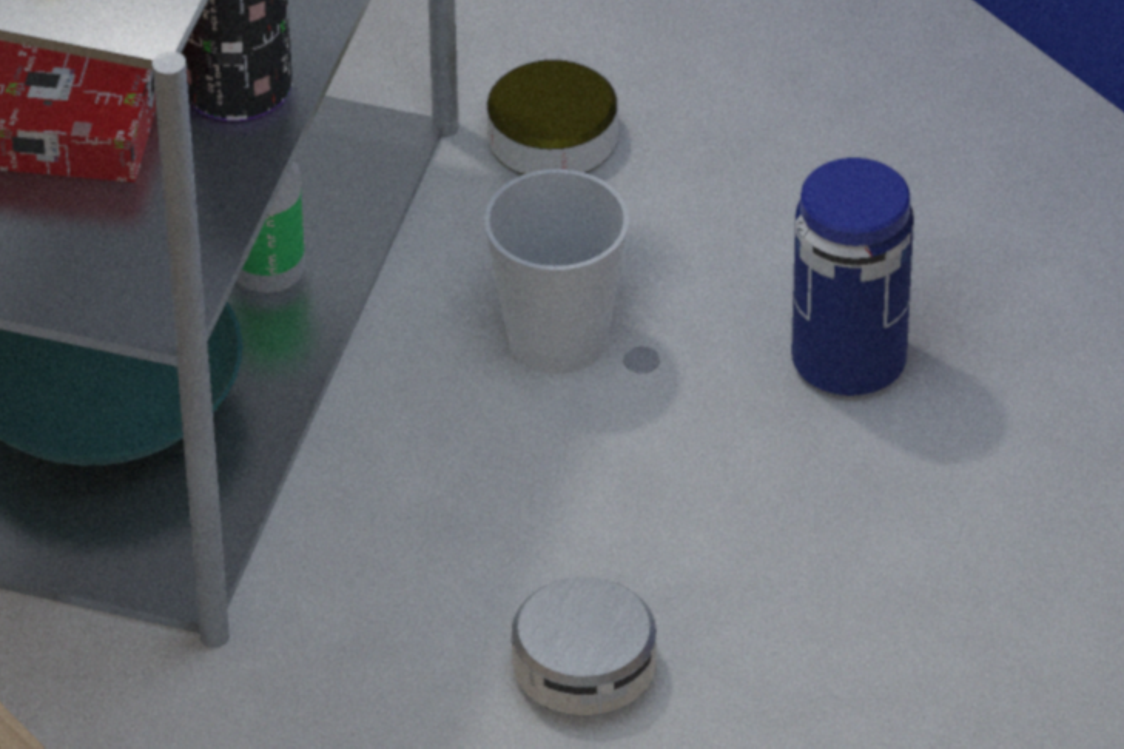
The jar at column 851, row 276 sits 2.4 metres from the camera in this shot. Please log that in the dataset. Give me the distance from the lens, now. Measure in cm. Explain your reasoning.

Distance ~ 240.0 cm (from the question)
So the depth is 240.0 cm.
